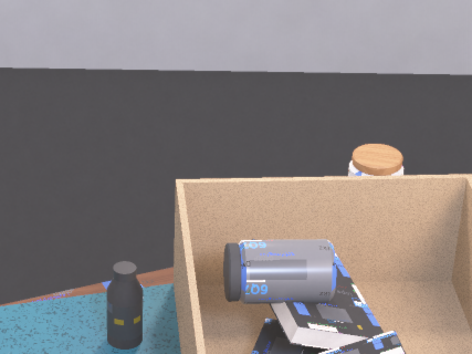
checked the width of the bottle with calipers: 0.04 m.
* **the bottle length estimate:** 0.11 m
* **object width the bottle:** 0.04 m
